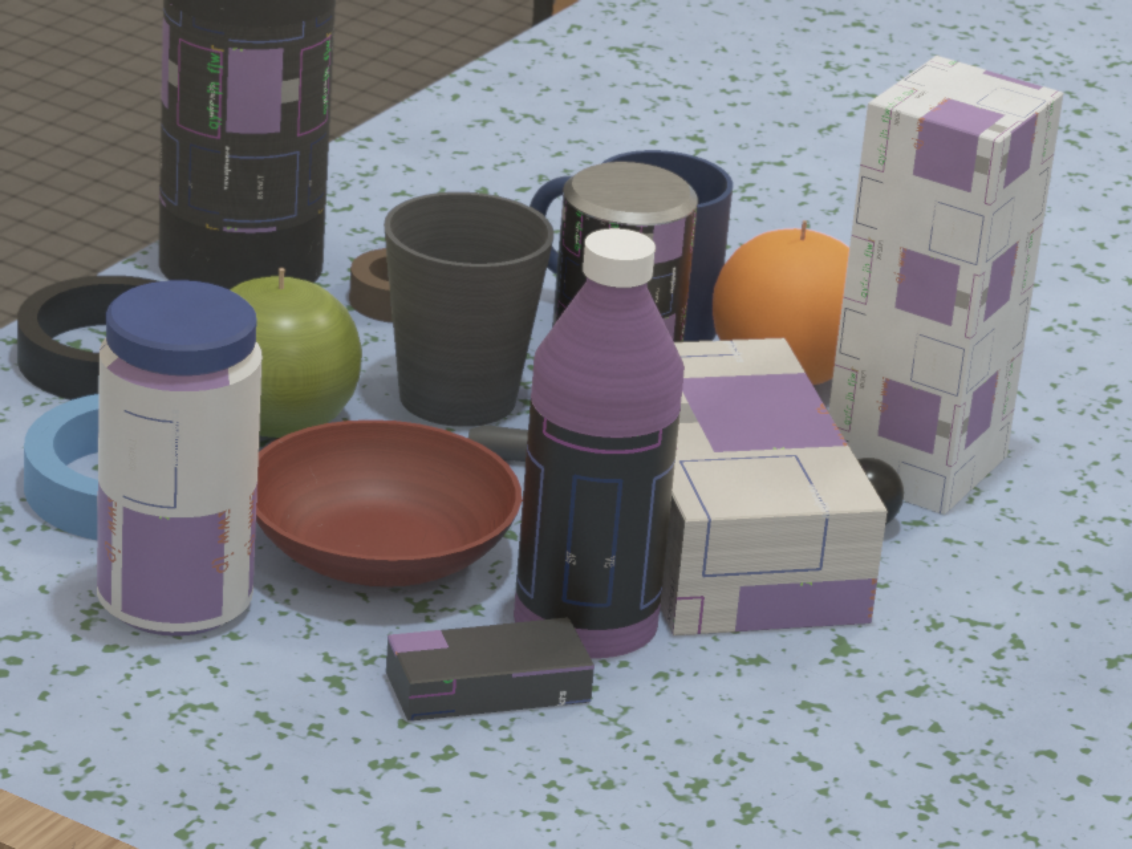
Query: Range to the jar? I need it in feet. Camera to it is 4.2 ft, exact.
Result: 4.2 ft
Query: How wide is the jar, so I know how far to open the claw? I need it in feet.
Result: roughly 0.2 ft
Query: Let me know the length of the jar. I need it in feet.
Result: roughly 0.4 ft
